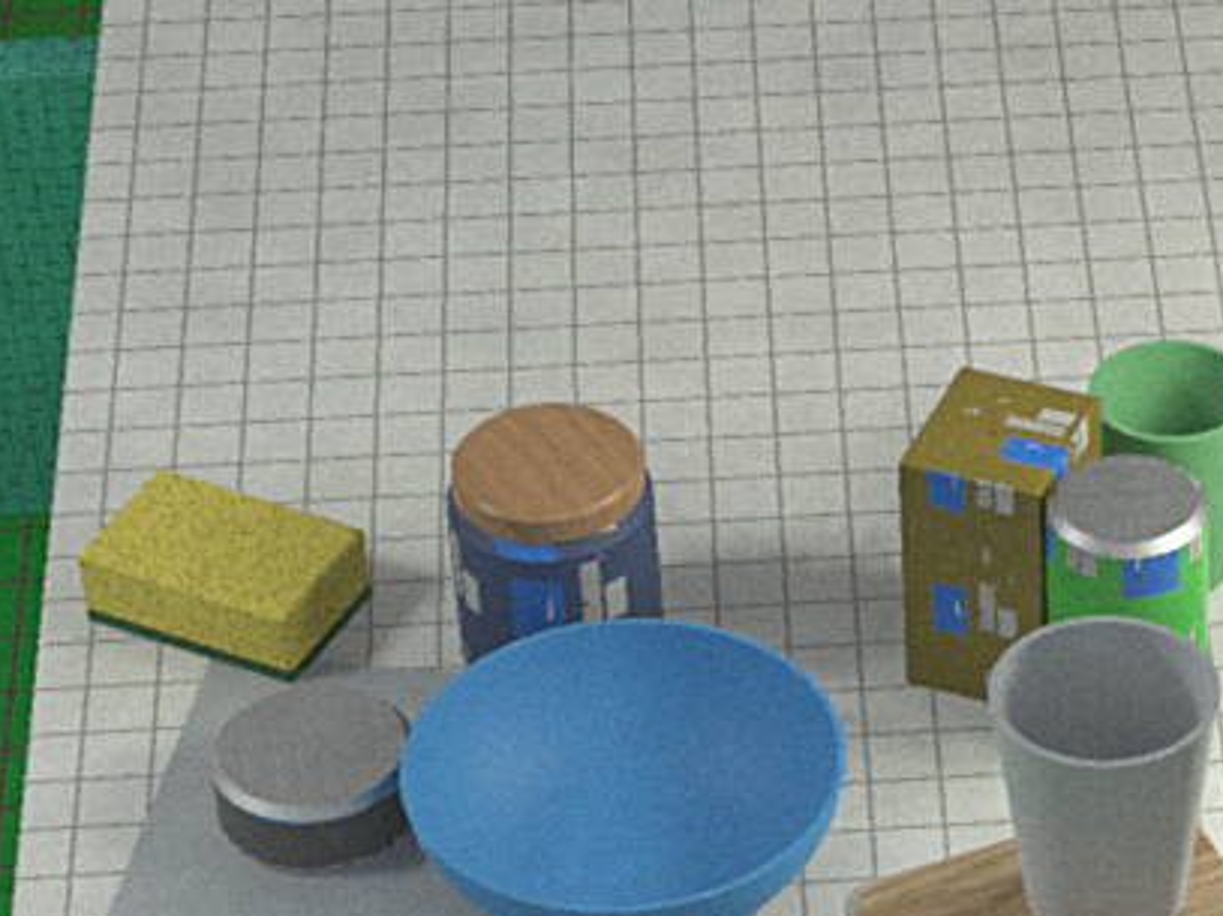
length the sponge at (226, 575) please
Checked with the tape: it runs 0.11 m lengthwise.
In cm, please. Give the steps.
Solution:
Physical span ≈ 11.0 cm, as given
Answer: 11.0 cm
